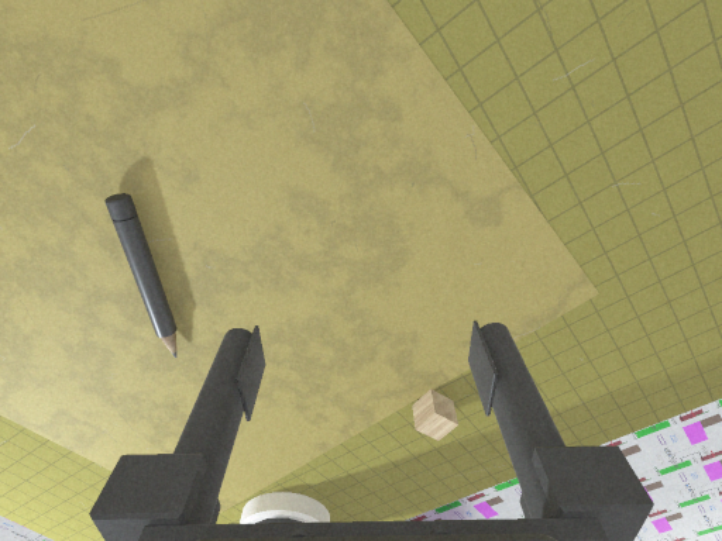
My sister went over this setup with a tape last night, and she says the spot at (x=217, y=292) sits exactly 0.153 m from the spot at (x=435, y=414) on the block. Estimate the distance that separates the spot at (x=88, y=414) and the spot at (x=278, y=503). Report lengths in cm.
15.8
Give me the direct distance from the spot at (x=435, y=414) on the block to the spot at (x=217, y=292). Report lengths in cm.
15.3
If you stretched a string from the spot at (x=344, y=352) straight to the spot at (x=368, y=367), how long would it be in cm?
1.9
